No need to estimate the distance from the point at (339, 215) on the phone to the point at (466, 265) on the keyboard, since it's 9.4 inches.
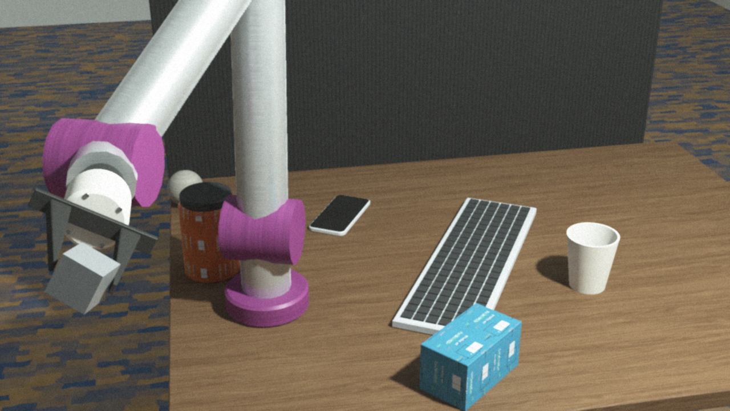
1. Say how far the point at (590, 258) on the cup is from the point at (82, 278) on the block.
It comes to 27.9 inches.
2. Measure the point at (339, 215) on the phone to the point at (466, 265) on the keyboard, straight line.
Straight line: 9.4 inches.
